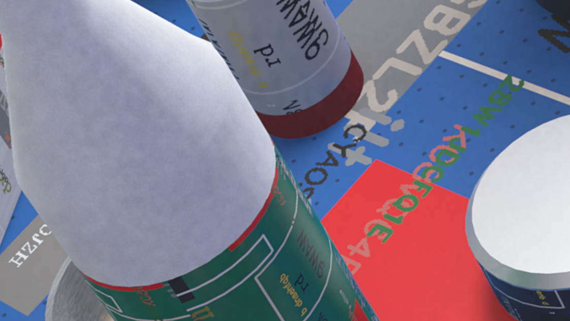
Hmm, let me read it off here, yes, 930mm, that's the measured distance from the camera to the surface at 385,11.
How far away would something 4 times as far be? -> 3720mm
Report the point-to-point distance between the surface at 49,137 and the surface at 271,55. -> approximately 224mm
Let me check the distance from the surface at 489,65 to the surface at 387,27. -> approximately 53mm
